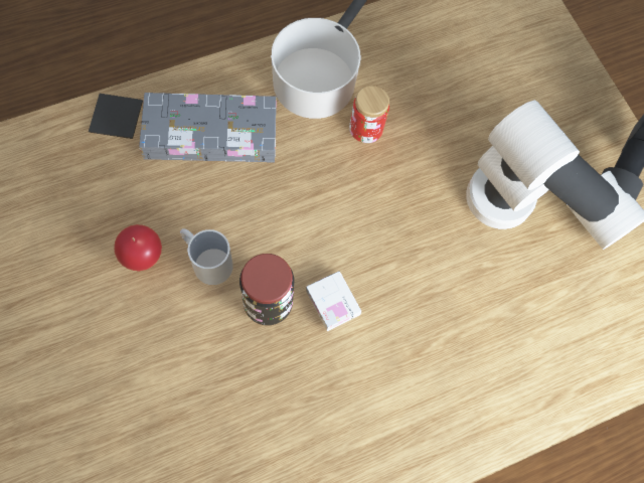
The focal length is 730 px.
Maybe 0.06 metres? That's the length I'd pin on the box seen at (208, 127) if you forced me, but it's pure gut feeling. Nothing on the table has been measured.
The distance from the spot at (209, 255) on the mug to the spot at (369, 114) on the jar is 0.39 metres.
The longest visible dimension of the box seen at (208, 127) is 0.25 metres.
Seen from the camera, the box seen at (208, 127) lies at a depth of 1.36 metres.
